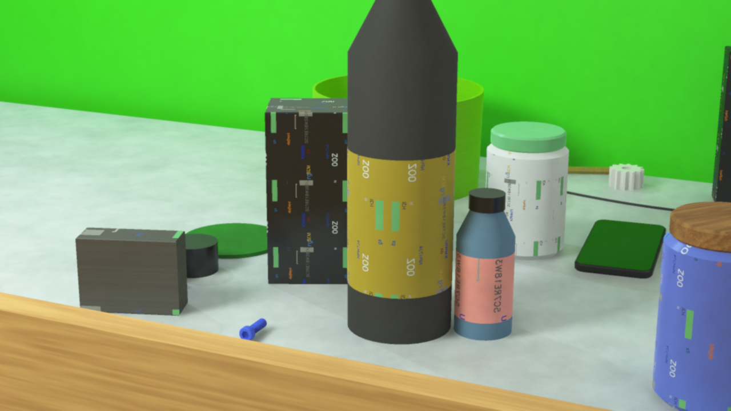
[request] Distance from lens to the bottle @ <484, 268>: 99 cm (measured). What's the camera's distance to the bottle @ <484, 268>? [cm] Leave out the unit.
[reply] 99
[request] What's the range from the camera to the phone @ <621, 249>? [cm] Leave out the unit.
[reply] 120.7
